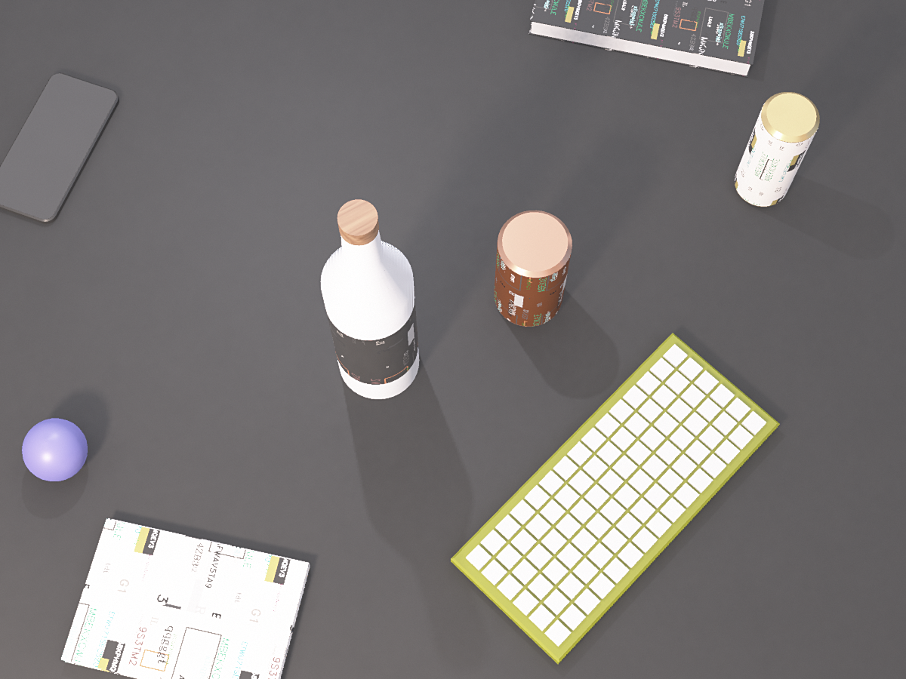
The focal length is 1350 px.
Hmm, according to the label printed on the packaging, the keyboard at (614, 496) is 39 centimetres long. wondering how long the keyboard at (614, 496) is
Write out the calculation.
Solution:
Real size = 39.0 cm, as given
There's nothing to calculate: the length is 39.0 cm.
